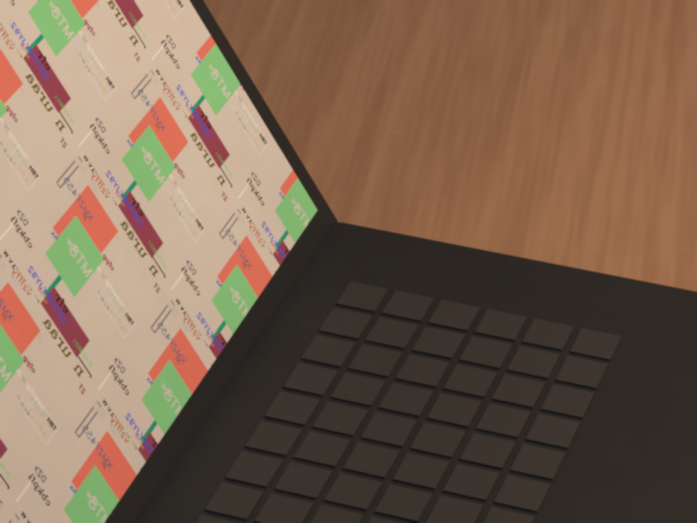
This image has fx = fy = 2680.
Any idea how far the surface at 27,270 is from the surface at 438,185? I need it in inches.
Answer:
10.3 inches.
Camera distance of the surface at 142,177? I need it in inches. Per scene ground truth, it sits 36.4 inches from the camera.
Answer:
36.4 inches.
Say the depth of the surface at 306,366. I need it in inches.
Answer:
37 inches.
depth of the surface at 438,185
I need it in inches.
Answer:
41.6 inches.
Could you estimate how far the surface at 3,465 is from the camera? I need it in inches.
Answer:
32.6 inches.
